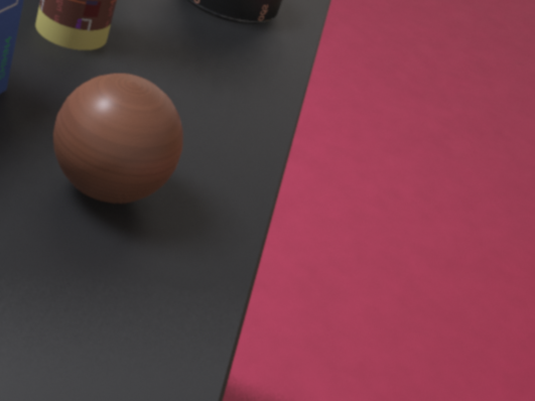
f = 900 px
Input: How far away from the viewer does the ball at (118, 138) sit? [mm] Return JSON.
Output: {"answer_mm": 430}
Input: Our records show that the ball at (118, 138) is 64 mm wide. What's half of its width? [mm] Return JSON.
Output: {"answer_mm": 32}
